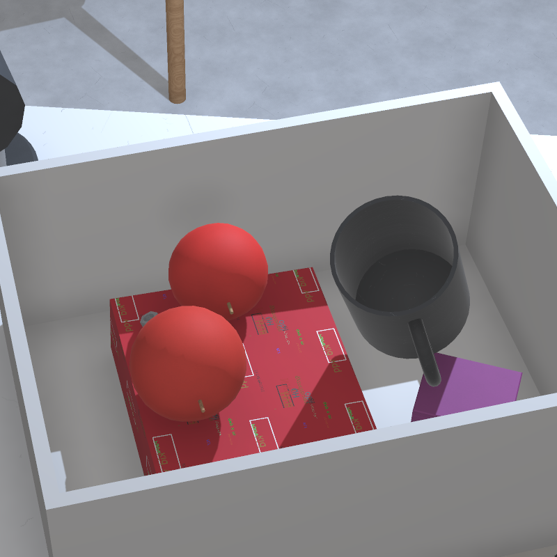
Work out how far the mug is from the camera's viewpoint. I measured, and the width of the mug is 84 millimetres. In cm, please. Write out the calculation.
Actual size = 8.4 cm (as stated)
Opposite edges: (352, 318), (462, 264)
Apparent size = sqrt((462 - 352)^2 + (318 - 264)^2) = 123 px
Focal length: about 1510 px
Distance = focal length * actual size / apparent size = 1510 * 8.4 / 123 = 103.1 cm
